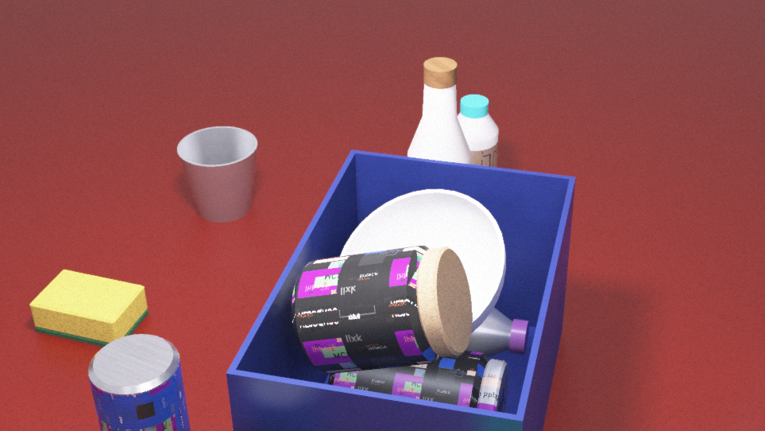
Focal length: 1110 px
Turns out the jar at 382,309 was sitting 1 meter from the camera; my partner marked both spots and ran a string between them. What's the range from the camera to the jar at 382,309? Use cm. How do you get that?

Distance from the camera ≈ 100.0 cm (as stated)
So the depth is 100.0 cm.
